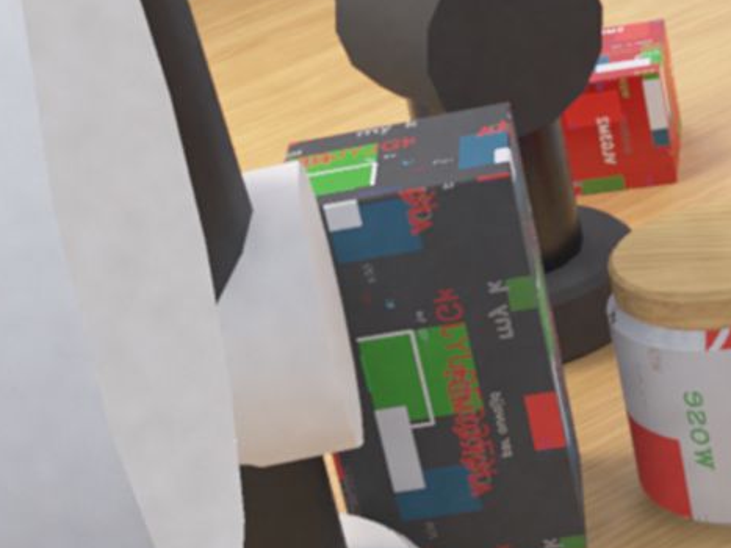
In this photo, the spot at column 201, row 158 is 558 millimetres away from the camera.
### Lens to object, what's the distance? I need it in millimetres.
558 millimetres.

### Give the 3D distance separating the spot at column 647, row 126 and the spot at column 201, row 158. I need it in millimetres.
I get 475 millimetres.

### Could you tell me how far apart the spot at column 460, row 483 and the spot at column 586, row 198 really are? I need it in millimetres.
It comes to 328 millimetres.

